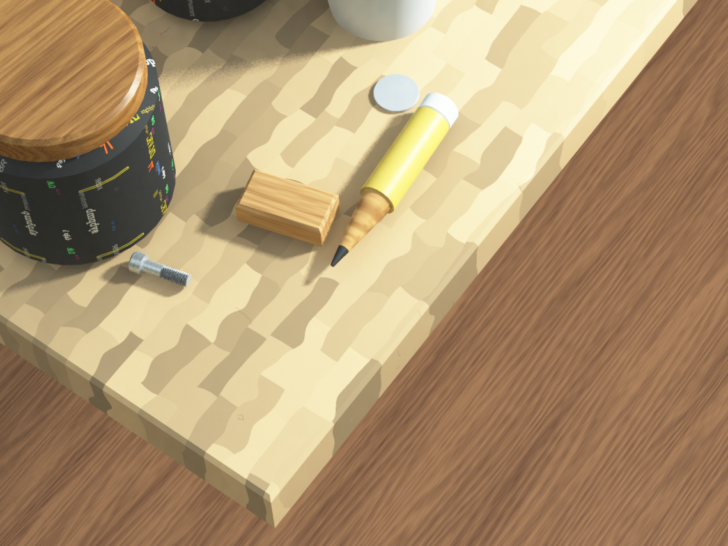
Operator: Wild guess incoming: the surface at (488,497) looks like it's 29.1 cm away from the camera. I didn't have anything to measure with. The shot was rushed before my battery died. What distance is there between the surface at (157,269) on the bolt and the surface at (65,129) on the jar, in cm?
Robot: 9.2
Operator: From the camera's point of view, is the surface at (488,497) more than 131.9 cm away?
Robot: yes
